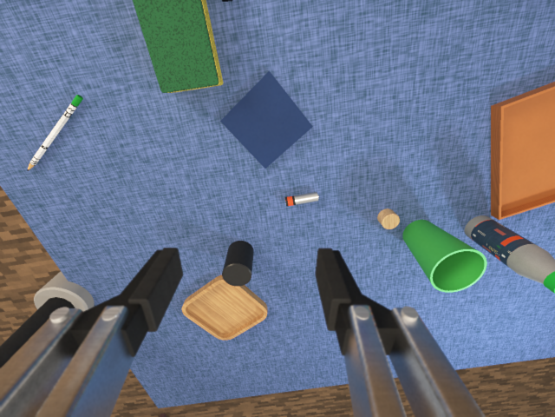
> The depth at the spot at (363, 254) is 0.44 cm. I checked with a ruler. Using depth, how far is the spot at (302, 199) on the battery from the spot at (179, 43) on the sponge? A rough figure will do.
0.24 metres.
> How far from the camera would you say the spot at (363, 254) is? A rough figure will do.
I think there's been a mix-up: it looks like 0.44 metres, not 0.44 cm.
